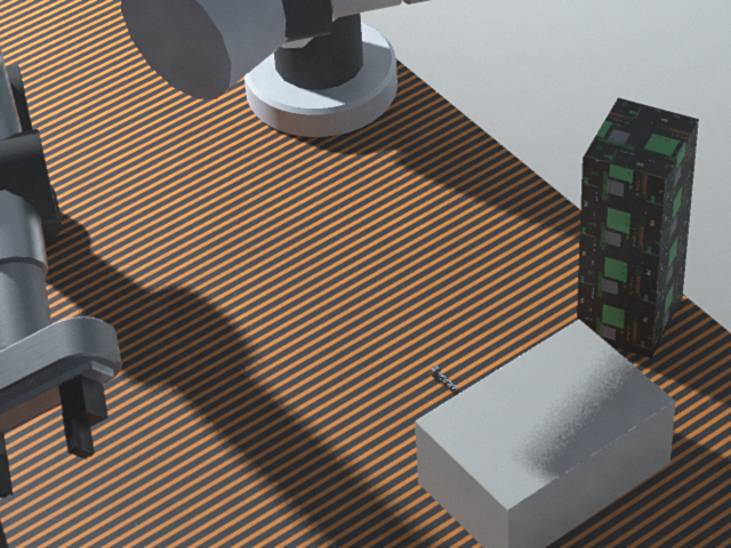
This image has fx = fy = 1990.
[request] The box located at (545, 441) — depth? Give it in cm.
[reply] About 148 centimetres.
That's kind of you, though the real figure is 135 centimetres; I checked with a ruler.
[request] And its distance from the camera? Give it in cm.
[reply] The depth is 135 centimetres.
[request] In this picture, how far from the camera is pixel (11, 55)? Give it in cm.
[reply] 178 centimetres.
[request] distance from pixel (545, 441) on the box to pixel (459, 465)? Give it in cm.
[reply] It comes to 6 centimetres.
